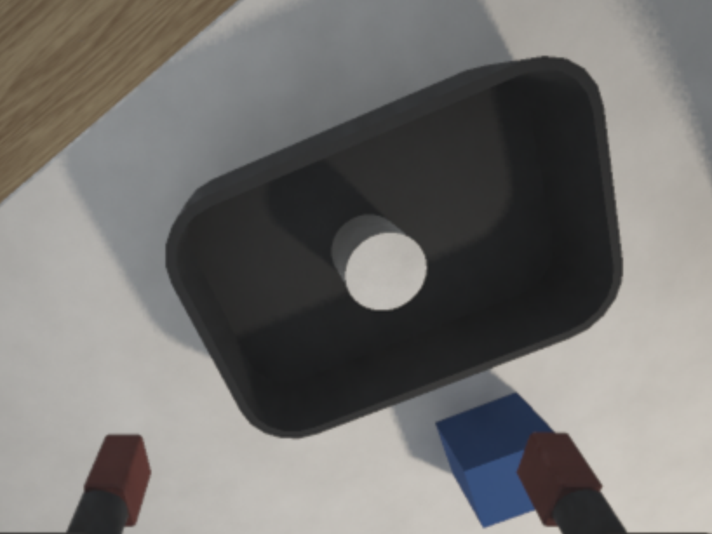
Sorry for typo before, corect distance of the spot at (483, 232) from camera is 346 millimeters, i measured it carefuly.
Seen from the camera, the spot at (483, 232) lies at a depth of 346 millimeters.
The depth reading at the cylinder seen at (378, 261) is 282 millimeters.
